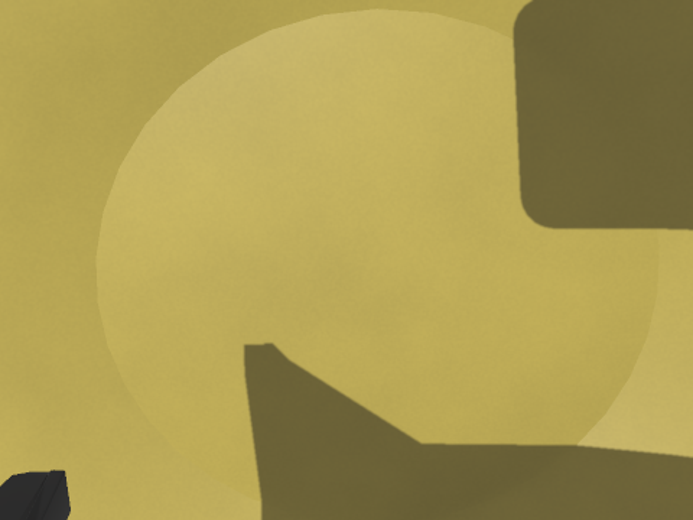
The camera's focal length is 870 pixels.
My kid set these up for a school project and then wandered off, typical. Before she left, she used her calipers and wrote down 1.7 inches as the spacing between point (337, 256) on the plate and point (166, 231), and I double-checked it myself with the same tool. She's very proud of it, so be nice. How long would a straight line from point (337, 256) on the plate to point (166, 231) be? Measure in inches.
It's 1.7 inches.
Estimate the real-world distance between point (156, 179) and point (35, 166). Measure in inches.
Straight line: 1.1 inches.
